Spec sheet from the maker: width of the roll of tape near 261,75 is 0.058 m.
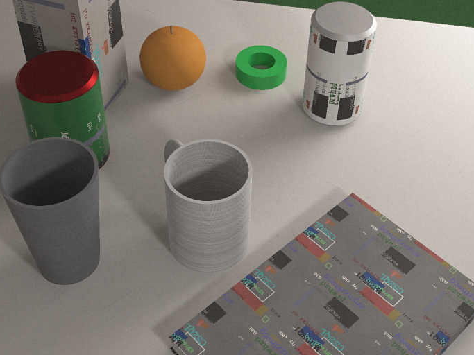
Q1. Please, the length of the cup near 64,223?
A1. 0.124 m

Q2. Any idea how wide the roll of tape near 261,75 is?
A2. 0.058 m

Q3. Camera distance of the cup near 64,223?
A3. 0.536 m

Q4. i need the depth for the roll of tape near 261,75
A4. 0.791 m

